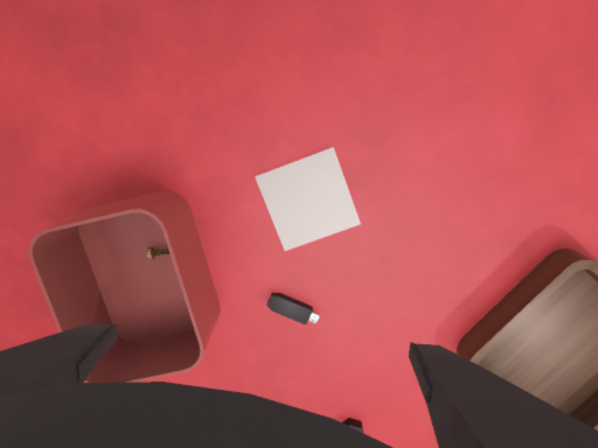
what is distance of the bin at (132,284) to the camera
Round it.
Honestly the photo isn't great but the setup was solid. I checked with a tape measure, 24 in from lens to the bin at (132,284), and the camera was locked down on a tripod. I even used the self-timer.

24 in.

